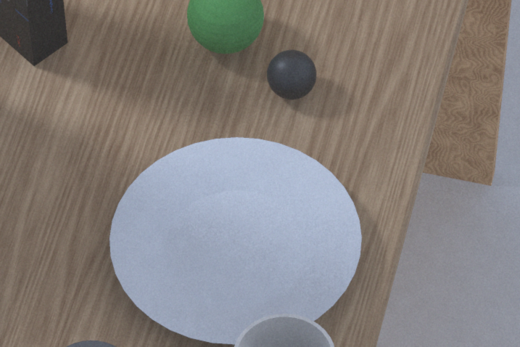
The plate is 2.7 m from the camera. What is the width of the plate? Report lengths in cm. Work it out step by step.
Depth ~ 270.0 cm (given)
Edges: (115, 272), (352, 203)
Size in the image = sqrt((352 - 115)**2 + (272 - 203)**2) = 247 px
Focal length ~ 2770 px
True size = depth * size in the image / focal length = 270.0 * 247 / 2770 = 24.1 cm
